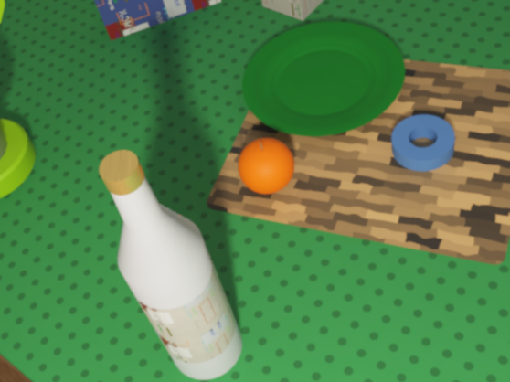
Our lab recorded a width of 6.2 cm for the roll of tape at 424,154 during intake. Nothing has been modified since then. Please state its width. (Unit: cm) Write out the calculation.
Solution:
Physical size = 6.2 cm (as stated)
Answer: 6.2 cm
